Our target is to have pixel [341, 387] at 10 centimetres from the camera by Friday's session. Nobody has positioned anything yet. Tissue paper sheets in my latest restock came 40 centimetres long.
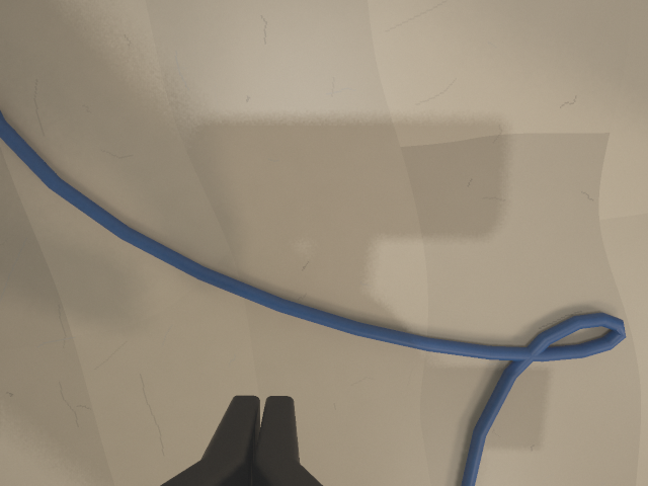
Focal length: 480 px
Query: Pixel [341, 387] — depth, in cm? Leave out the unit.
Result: 12.9
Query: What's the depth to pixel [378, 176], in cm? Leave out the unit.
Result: 11.8
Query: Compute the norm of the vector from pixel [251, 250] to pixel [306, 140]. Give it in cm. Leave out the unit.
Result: 3.1
